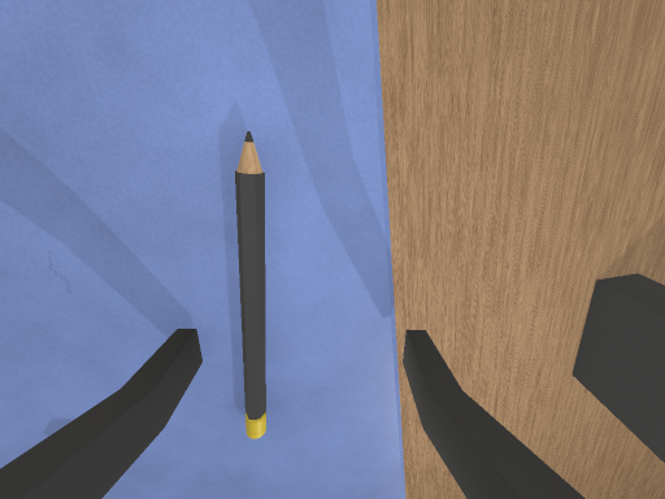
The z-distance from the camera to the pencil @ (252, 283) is 8.7 centimetres.
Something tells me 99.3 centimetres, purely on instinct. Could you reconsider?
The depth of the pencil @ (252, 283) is 8.7 centimetres.
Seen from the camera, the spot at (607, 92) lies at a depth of 88.5 centimetres.
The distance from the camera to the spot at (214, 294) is 9.5 centimetres.
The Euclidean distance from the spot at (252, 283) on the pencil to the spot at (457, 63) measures 98.1 centimetres.
